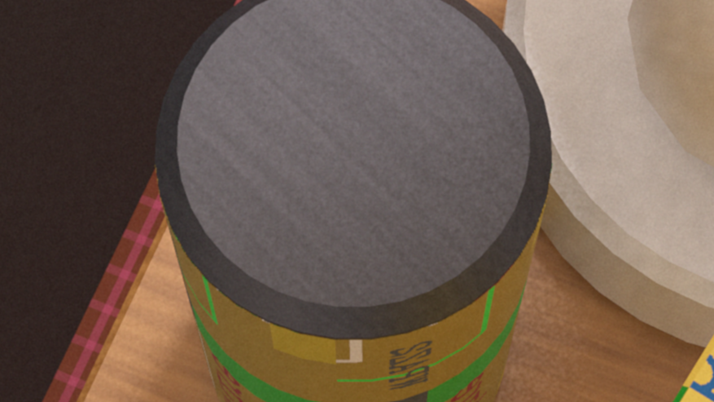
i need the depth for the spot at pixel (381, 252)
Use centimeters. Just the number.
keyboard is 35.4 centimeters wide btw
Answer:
32
